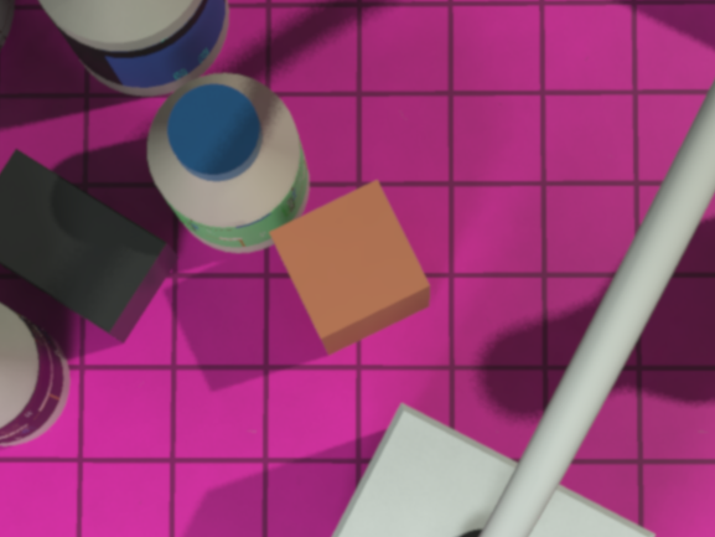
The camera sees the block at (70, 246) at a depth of 31 inches.
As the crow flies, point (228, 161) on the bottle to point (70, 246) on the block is 3.7 inches.
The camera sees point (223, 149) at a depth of 28.4 inches.
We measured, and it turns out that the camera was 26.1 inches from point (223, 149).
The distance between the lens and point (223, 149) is 26.1 inches.
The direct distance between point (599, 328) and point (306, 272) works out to 9.2 inches.
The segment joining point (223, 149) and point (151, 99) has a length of 4.4 inches.
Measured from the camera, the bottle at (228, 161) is 26.1 inches away.
